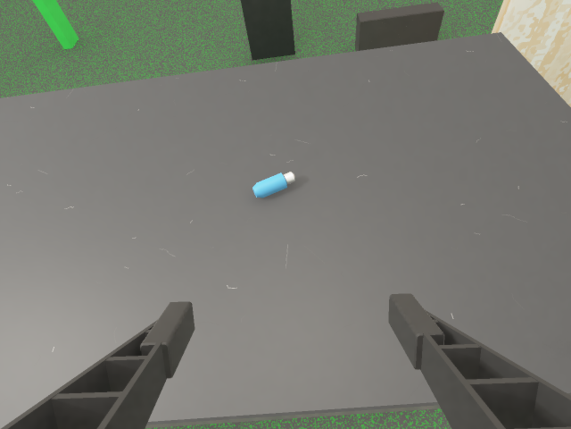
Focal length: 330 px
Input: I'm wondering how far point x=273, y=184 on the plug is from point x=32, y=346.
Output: 297 mm
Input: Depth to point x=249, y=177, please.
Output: 432 mm
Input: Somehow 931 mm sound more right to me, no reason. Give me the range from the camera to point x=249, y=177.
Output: 432 mm
